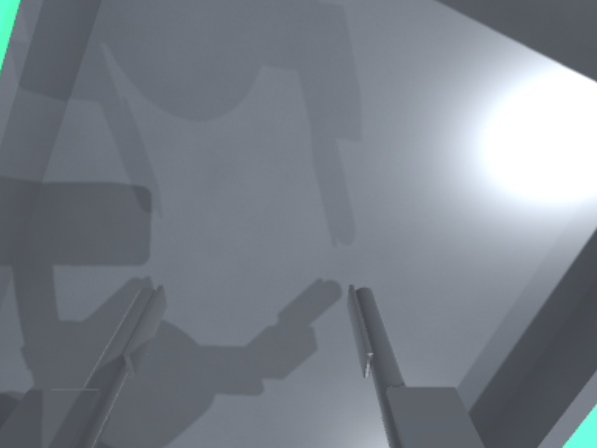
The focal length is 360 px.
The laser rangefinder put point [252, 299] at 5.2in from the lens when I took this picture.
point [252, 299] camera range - 5.2in.
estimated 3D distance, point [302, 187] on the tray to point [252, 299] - 1.8in.
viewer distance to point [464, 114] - 4.7in.
